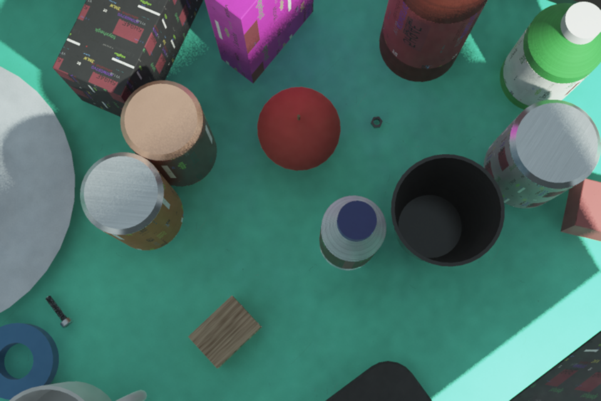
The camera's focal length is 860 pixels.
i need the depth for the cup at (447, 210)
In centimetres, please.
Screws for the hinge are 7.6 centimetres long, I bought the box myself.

In camera coordinates, the cup at (447, 210) has a depth of 79.1 centimetres.

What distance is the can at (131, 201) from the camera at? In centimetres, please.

The camera is separated from the can at (131, 201) by 67.3 centimetres.

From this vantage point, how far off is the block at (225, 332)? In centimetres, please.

The block at (225, 332) is at a depth of 75.6 centimetres.

